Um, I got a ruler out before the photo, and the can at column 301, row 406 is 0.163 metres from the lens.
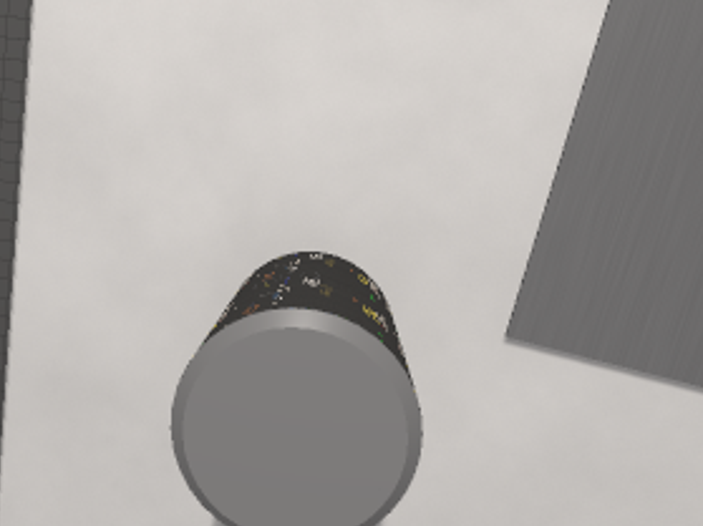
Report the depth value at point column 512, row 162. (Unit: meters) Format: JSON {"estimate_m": 0.251}
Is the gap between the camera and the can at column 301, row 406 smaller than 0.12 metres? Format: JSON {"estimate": false}
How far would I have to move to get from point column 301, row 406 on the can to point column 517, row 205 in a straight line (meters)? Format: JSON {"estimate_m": 0.116}
